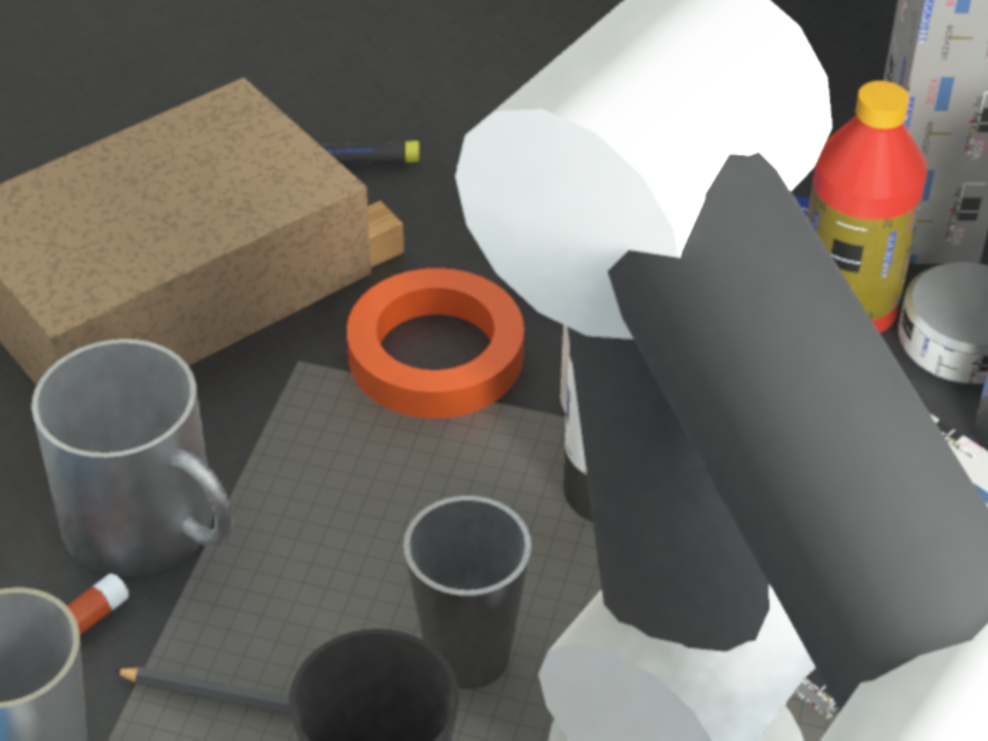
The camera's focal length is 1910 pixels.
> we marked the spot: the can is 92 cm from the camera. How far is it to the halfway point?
46 cm
